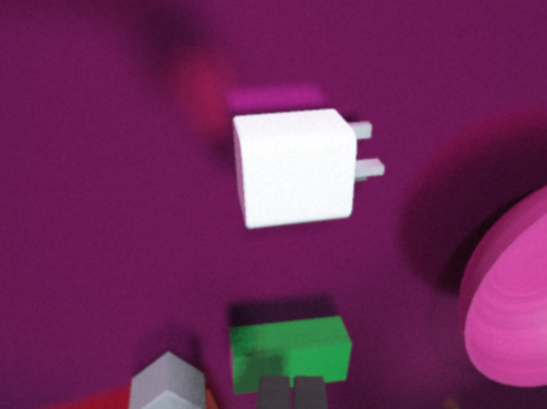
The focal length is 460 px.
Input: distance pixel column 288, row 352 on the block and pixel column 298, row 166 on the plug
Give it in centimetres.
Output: Straight line: 12.3 centimetres.
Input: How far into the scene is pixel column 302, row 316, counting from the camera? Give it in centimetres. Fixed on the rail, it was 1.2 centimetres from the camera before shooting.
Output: It looks closer to 27.8 centimetres, so I'd double-check that 1.2 centimetres.
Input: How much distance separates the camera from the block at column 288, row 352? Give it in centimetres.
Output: The block at column 288, row 352 sits about 25.7 centimetres away.
